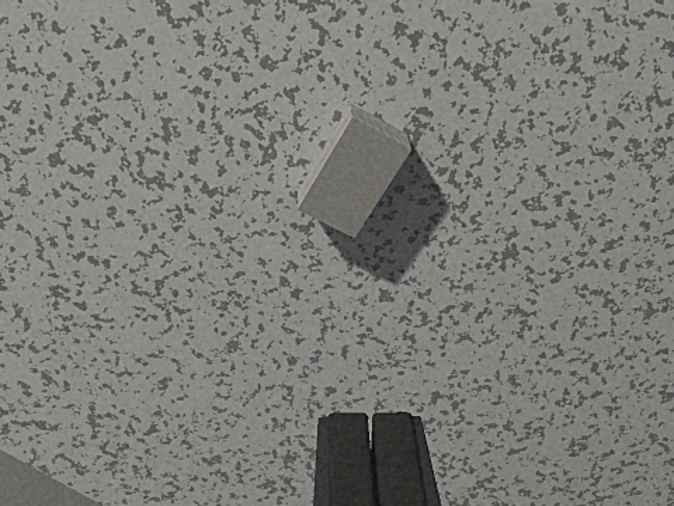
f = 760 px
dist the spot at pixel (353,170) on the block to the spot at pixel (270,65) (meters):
0.04
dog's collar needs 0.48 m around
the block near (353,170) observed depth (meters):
0.25
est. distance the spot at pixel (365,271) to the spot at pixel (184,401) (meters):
0.1
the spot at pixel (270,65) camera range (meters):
0.25
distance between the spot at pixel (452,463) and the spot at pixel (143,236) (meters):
0.17
